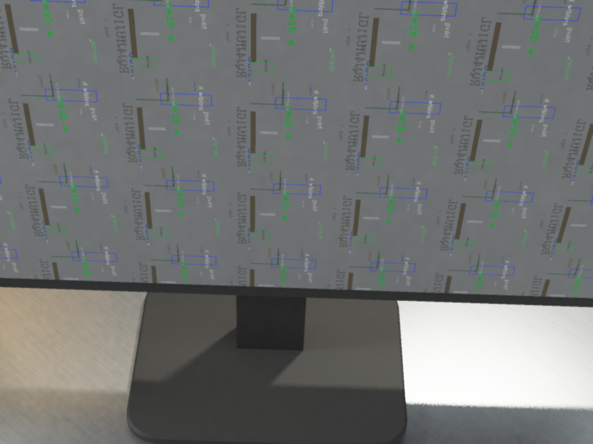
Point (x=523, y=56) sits 25.5 inches from the camera.
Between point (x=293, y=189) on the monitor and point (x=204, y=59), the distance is 4.8 inches.
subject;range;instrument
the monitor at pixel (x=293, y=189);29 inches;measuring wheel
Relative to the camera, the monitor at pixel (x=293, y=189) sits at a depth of 29 inches.
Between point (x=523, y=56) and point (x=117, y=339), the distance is 16.9 inches.
